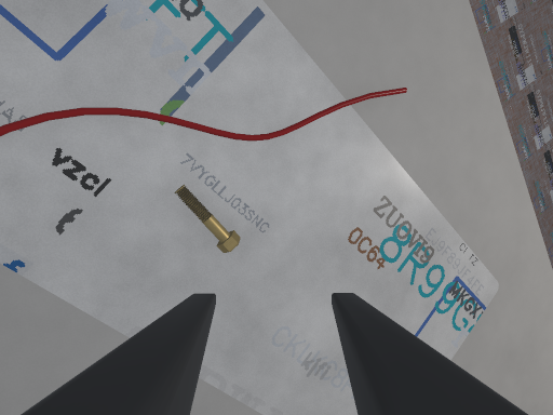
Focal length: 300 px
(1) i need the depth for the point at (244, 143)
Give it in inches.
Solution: About 7.5 in.
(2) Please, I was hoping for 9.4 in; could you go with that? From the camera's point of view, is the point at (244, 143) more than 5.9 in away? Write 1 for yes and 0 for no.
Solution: 1
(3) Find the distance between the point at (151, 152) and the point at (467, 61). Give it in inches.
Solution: About 9.9 in.
